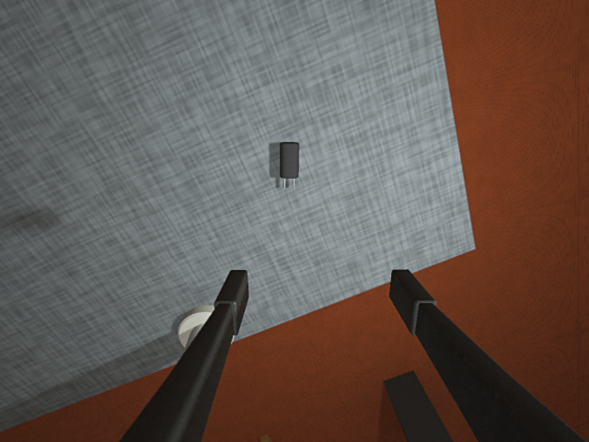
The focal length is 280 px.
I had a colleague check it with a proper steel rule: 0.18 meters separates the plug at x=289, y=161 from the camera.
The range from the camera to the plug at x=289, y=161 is 0.18 meters.
